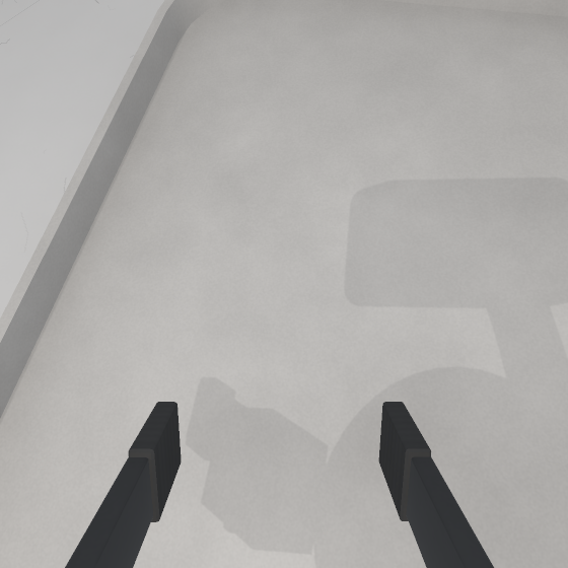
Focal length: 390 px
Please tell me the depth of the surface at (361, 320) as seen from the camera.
11.5 cm
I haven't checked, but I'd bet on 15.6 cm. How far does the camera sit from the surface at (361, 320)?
11.5 cm
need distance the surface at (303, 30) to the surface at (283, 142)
5.4 cm
